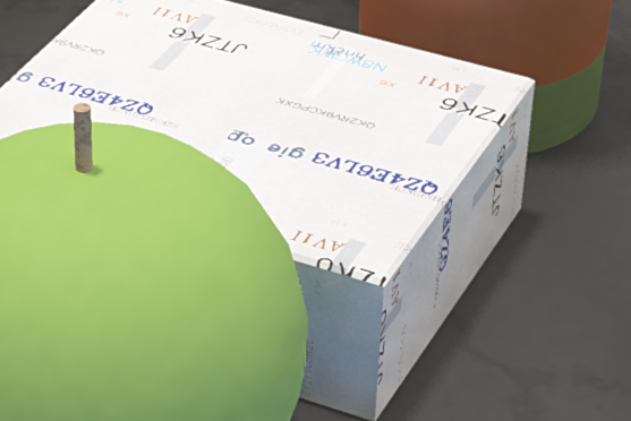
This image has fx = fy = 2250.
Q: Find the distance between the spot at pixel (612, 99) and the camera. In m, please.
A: 0.45
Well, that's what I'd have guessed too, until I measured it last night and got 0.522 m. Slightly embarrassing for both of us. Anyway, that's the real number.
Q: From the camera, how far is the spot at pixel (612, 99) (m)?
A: 0.522
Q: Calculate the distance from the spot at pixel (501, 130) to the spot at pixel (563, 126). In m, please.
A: 0.055
